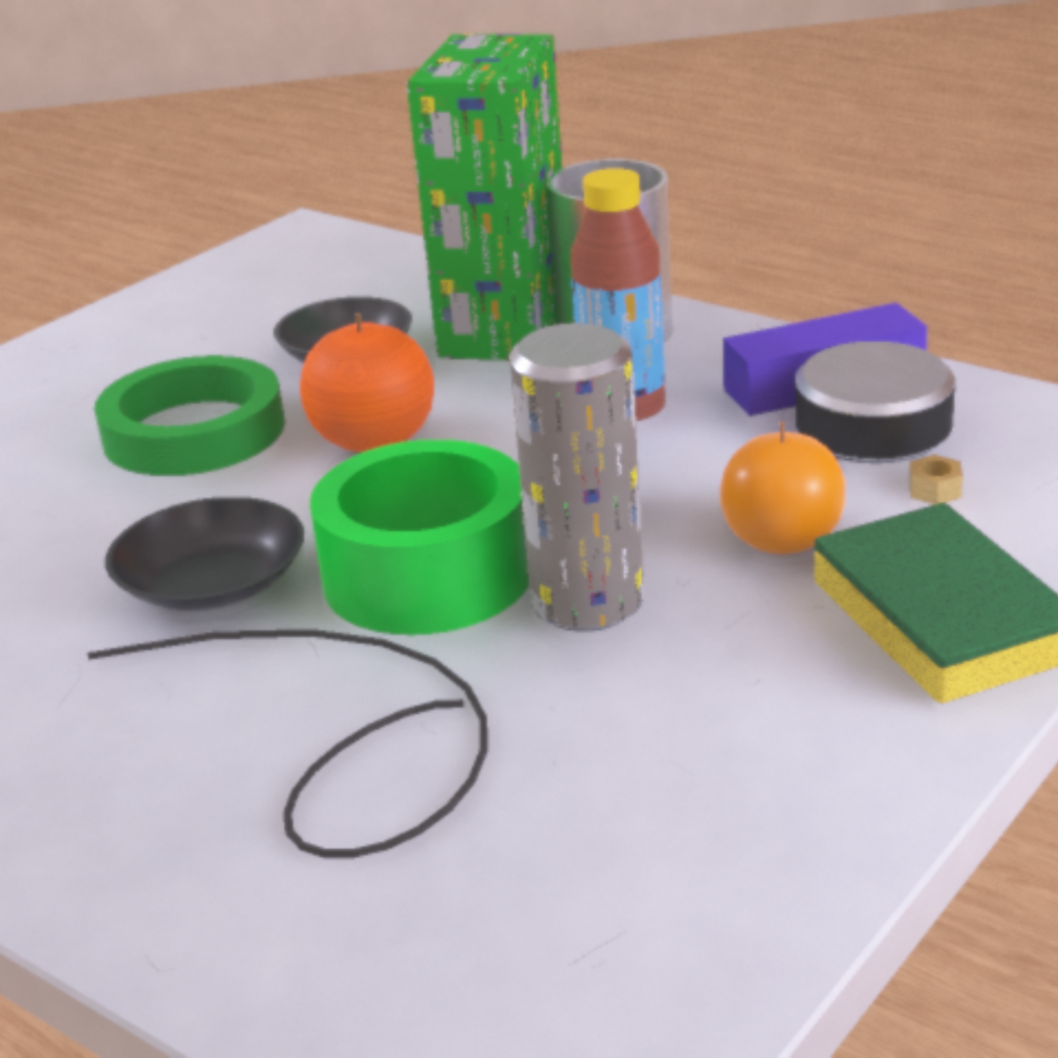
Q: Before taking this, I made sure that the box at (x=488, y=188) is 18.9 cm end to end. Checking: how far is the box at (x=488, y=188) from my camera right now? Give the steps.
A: Actual size = 18.9 cm (from the question)
Endpoints: (478, 36), (500, 359)
Apparent size = √((500 − 478)² + (359 − 36)²) = 324 px
Focal length ≈ 1790 px
Depth = focal length × actual size ÷ apparent size = 1790 × 18.9 ÷ 324 = 104.4 cm
